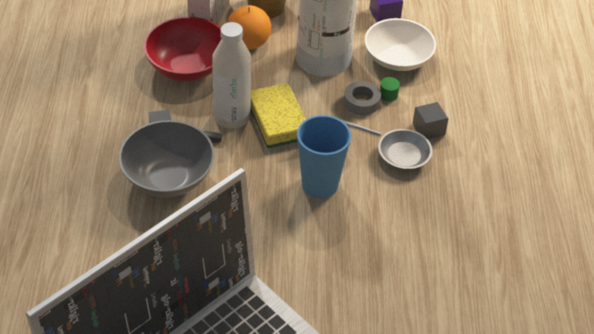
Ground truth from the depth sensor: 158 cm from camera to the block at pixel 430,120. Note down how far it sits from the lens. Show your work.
Depth ≈ 158.0 cm (from the question)
So the depth is 158.0 cm.
